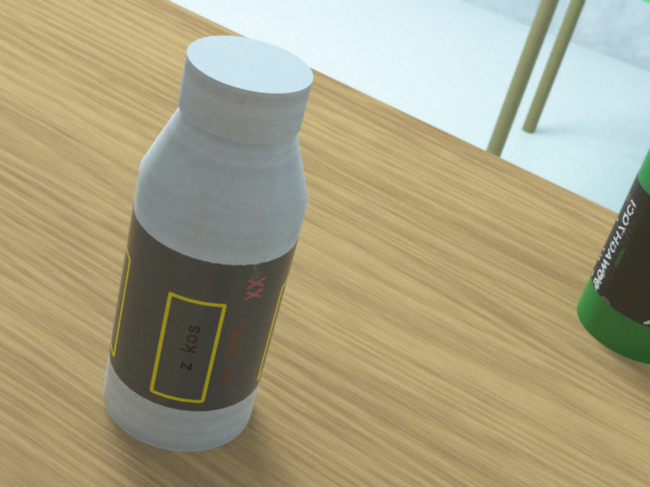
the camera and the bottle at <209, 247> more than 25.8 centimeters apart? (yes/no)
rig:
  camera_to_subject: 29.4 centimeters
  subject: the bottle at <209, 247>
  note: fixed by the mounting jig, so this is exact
Yes
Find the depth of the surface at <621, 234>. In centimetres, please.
~43.5 centimeters
